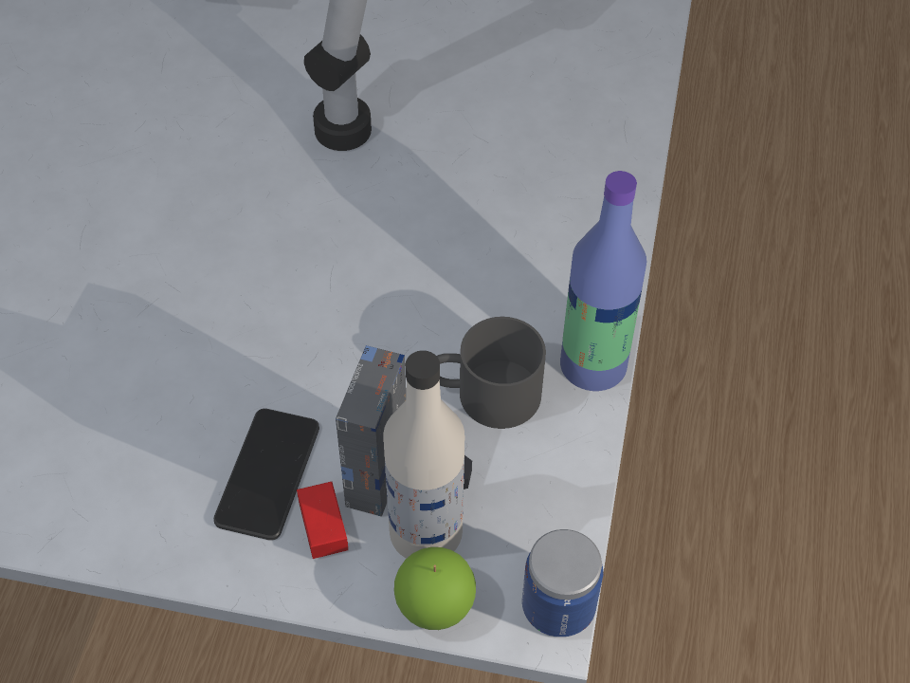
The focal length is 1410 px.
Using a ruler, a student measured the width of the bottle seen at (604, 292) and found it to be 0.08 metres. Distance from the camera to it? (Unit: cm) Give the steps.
Real size ≈ 8.0 cm (given)
Edges: (569, 275), (642, 285)
Apparent size = √((642 - 569)² + (285 - 275)²) = 74 px
Depth = focal length · real size / apparent size = 1410 · 8.0 / 74 = 152.4 cm
